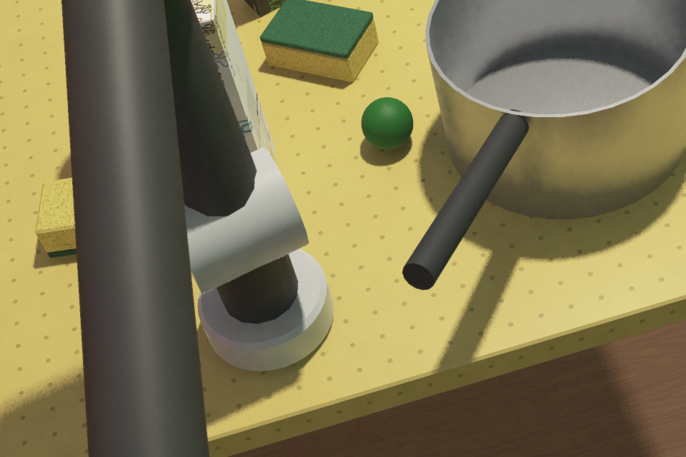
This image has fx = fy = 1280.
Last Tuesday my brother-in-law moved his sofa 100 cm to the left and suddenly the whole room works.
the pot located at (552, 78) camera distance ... 106.7 cm
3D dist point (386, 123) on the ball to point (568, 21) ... 18.4 cm
